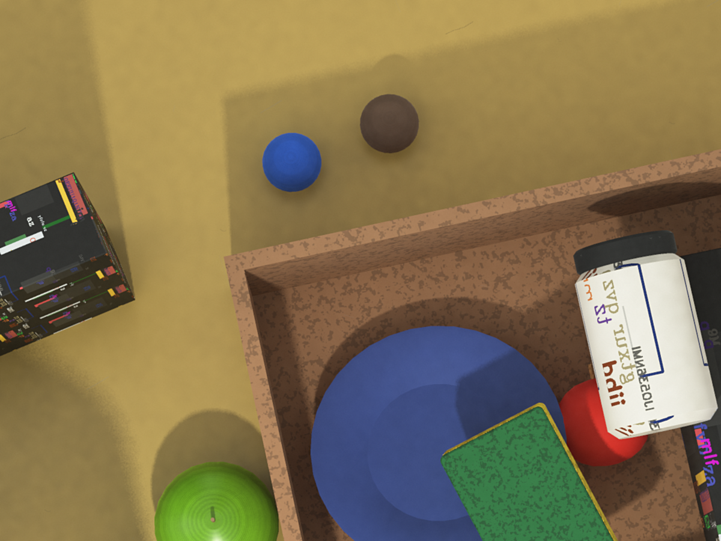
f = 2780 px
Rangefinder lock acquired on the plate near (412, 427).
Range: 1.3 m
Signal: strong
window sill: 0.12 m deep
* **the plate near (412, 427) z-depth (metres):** 1.3
